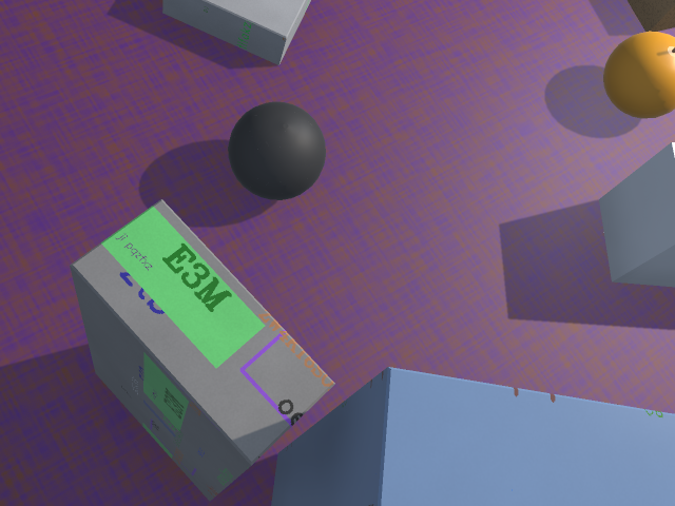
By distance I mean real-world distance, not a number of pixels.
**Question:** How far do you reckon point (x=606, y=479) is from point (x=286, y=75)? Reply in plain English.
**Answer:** Between point (x=606, y=479) and point (x=286, y=75), the distance is 34 centimetres.

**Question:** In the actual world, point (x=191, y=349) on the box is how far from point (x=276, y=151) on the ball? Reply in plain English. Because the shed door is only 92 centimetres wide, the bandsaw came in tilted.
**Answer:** Between point (x=191, y=349) on the box and point (x=276, y=151) on the ball, the distance is 18 centimetres.

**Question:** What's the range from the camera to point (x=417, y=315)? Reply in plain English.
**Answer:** The z-distance from the camera to point (x=417, y=315) is 45 centimetres.

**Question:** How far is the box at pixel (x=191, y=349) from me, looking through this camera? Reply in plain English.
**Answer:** In camera coordinates, the box at pixel (x=191, y=349) has a depth of 25 centimetres.

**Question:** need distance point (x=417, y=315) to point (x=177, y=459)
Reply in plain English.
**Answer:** Straight-line distance, point (x=417, y=315) to point (x=177, y=459): 16 centimetres.

